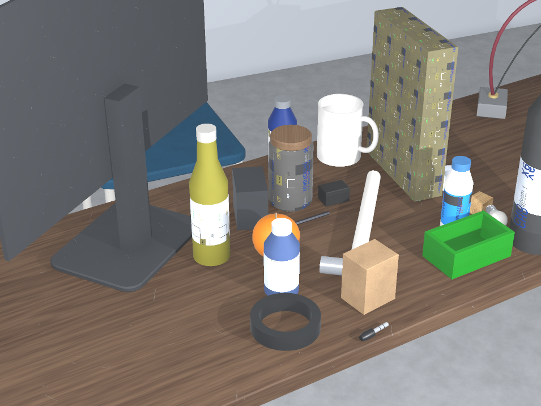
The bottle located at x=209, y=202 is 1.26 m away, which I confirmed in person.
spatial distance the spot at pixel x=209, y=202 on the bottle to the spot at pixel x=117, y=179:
0.13 m
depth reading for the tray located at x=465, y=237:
1.36 m
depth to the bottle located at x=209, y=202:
1.26 m
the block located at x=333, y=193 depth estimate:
1.43 m
